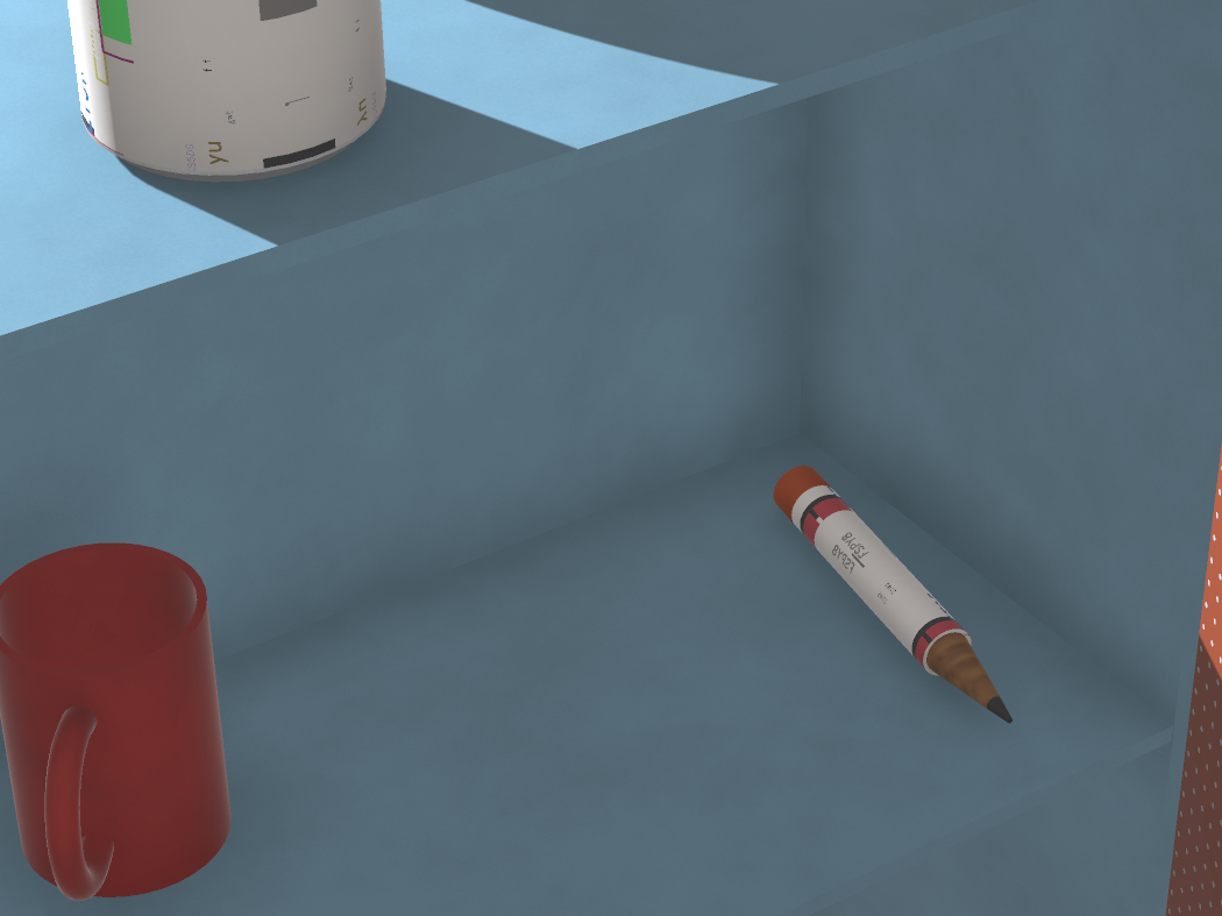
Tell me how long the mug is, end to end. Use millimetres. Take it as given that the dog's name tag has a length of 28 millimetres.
108
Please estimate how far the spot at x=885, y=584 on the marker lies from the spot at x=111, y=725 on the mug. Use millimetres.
277
